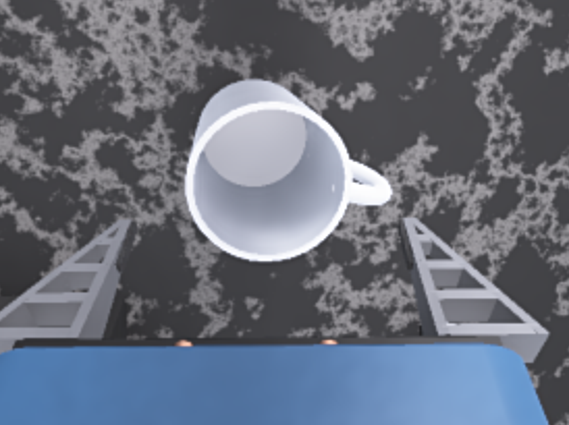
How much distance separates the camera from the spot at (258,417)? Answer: 102 millimeters.
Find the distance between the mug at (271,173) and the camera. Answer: 315 millimeters.
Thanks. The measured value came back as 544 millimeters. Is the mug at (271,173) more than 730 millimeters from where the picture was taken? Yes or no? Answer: No.
